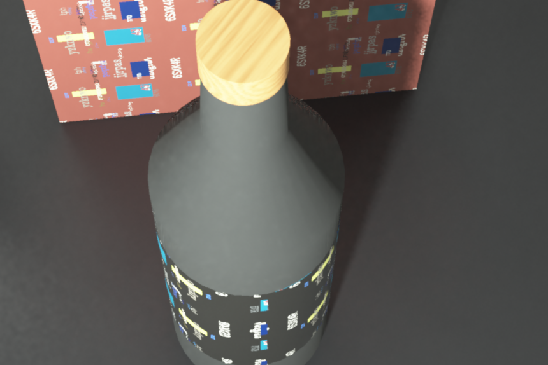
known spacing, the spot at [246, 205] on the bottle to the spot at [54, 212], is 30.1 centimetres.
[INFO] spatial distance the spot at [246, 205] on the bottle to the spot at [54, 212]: 30.1 centimetres
